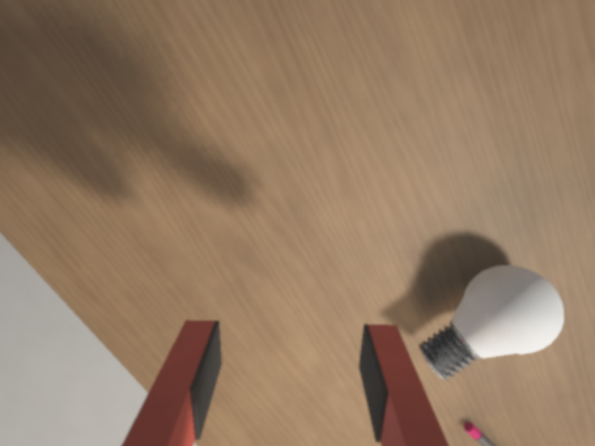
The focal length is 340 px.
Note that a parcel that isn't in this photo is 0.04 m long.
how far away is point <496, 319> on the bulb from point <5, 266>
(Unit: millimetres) Somewhere around 624mm.
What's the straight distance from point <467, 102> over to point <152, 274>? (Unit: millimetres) Estimated: 210mm.
